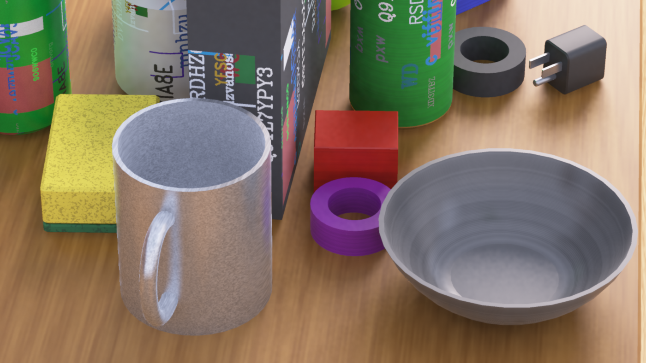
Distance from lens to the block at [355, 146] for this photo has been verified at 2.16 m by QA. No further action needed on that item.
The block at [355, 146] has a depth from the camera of 2.16 m.
